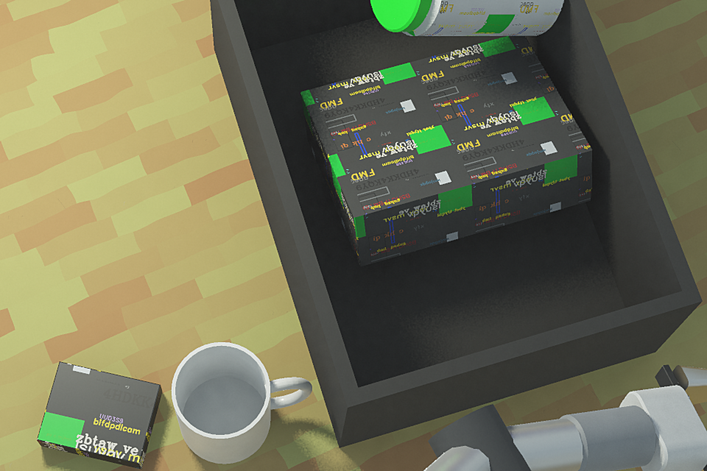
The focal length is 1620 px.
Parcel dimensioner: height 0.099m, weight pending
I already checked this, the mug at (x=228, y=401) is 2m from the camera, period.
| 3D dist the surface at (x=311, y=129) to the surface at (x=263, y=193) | 0.1m |
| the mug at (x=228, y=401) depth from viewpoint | 2m |
